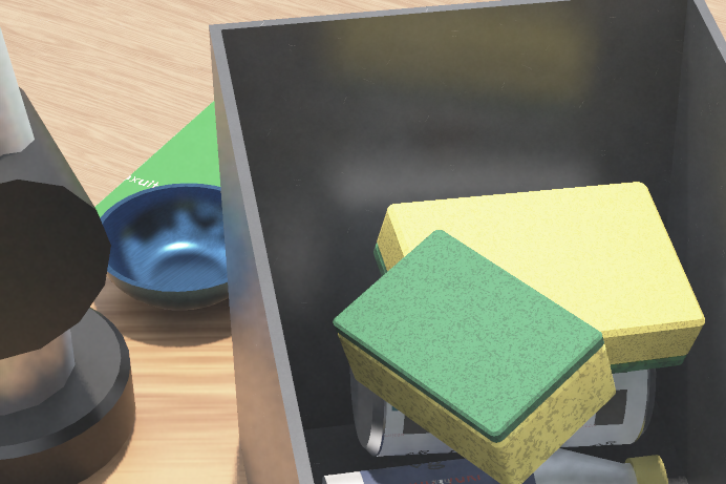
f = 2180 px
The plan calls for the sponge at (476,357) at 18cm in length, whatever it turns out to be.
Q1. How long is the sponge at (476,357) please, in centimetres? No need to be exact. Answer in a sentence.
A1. It's about 9cm long.

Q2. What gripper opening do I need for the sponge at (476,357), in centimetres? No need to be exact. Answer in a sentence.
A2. I'd estimate 6cm.

